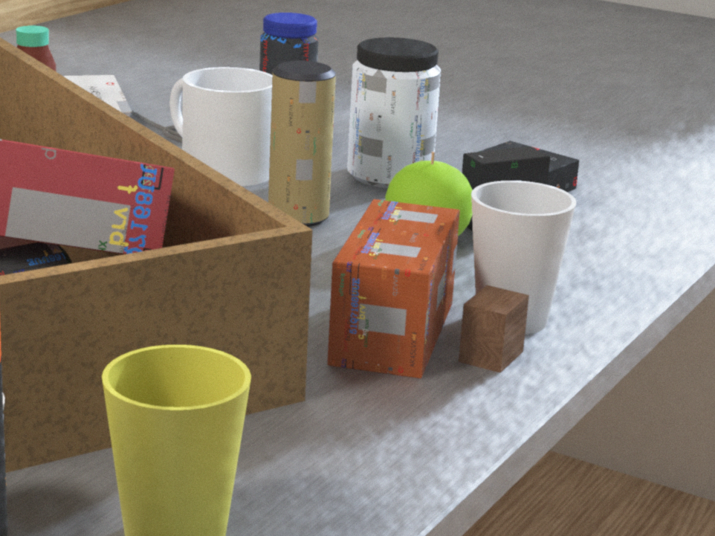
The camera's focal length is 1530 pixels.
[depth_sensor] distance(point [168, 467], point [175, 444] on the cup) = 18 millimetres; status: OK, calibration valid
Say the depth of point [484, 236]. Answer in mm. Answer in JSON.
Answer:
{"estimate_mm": 1313}
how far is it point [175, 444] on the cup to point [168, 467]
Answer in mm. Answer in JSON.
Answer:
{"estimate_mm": 18}
